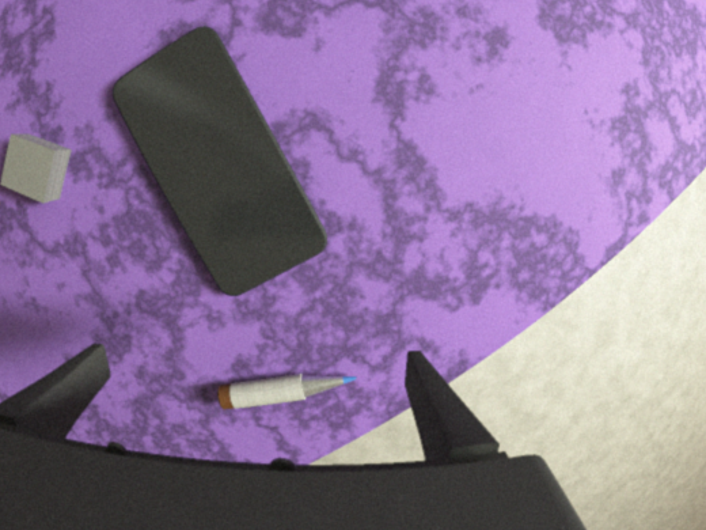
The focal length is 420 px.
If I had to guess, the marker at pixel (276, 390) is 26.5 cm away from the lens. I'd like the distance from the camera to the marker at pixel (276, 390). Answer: ~23.7 cm
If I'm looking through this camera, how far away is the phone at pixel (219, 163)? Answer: ~20.4 cm
